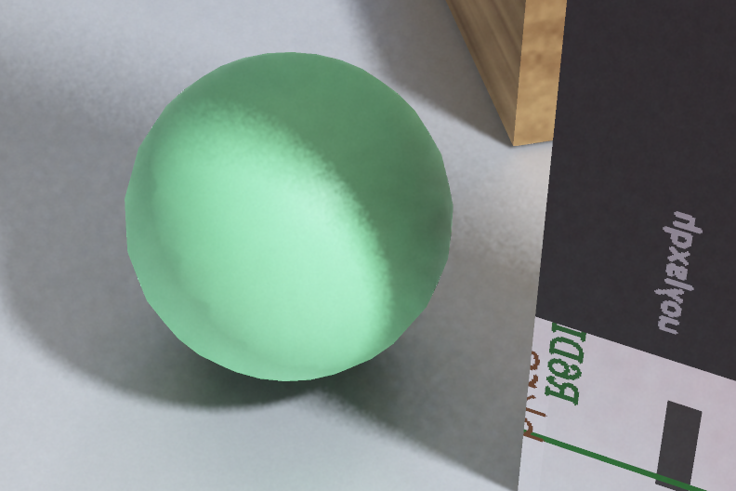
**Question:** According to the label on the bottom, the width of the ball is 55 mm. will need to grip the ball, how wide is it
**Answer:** 55 mm wide.

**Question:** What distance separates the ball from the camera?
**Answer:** It's 423 mm away.

